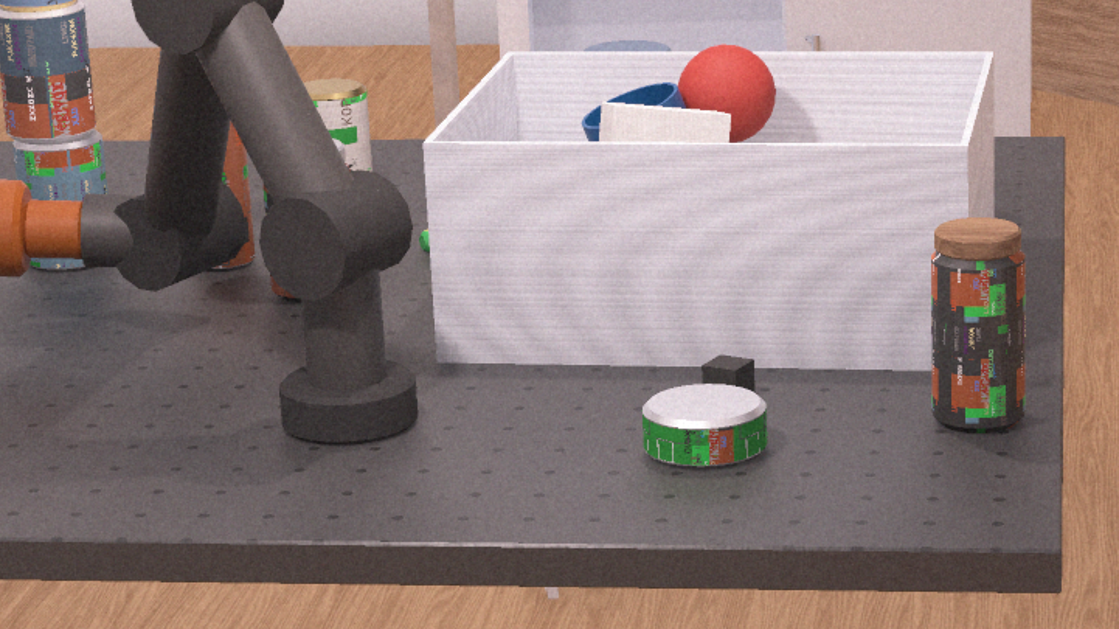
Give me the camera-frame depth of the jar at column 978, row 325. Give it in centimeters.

210 cm

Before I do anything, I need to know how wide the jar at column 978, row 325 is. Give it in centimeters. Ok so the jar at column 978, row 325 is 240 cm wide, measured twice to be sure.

It looks closer to 6 cm, so I'd double-check that 240 cm.

